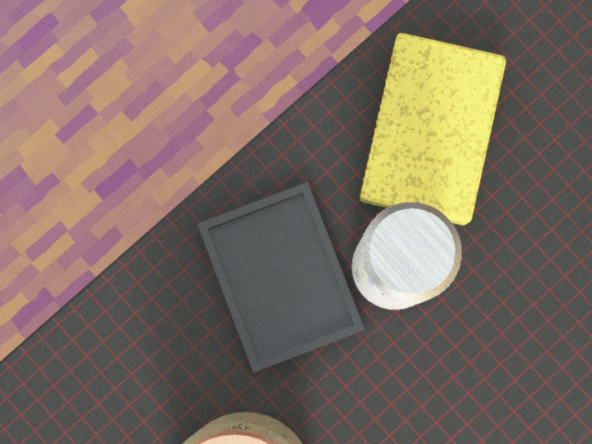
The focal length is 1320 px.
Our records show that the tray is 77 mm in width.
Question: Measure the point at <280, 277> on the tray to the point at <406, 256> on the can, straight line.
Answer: 158 mm

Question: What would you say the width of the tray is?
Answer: 77 mm

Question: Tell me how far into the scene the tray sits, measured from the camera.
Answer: 883 mm

